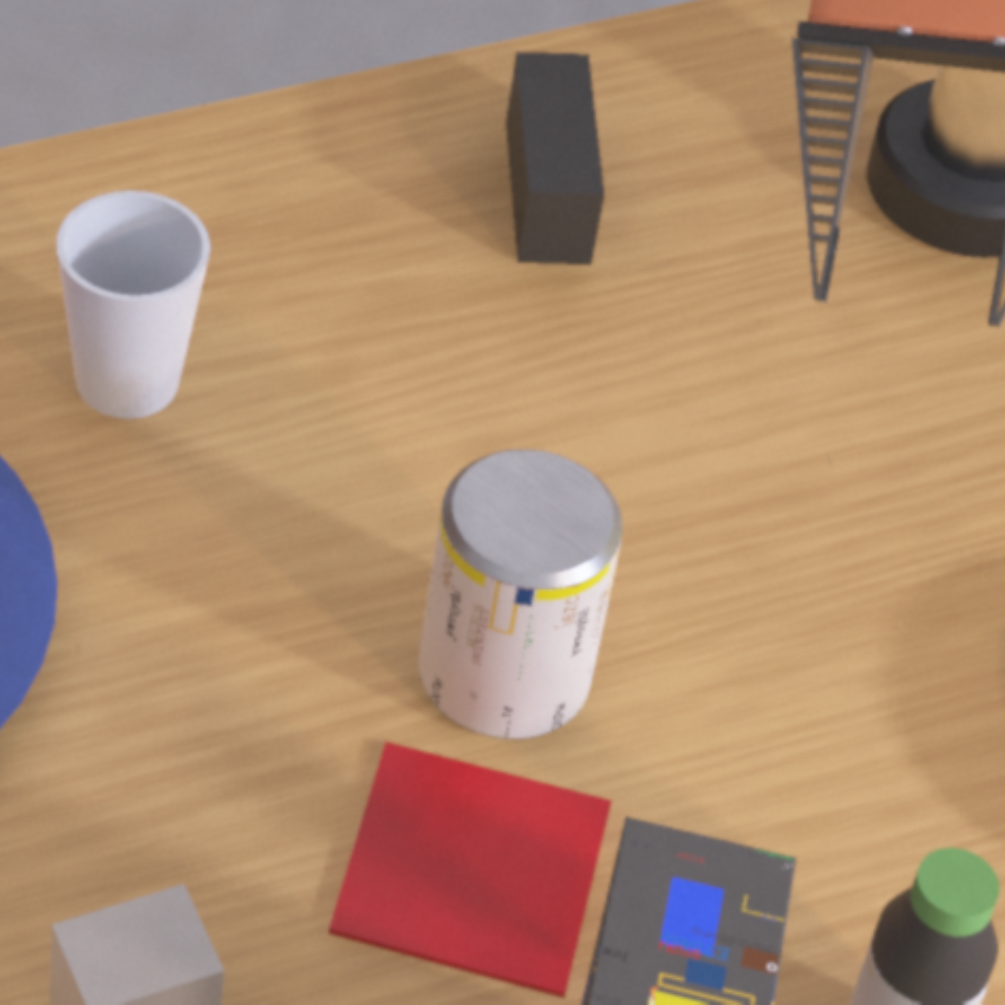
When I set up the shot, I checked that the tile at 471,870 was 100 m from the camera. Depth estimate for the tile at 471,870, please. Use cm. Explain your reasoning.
100 m can't be right, so I'll go by the picture.
True size ≈ 9.6 cm
Edges: (356, 836), (585, 898)
Size in the image = √((585 − 356)² + (898 − 836)²) = 237 px
Focal length ≈ 3350 px
Depth = focal length × true size / size in the image = 3350 × 9.6 / 237 = 135.7 cm
